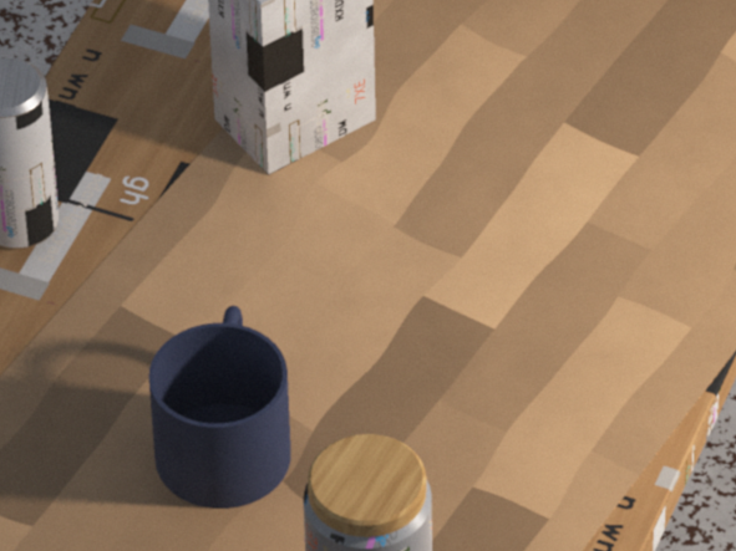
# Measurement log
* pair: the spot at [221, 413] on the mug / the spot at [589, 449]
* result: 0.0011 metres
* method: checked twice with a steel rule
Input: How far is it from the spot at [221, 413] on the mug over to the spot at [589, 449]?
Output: That 0.0011 metres doesn't fit this picture. I'd estimate 0.24 metres.
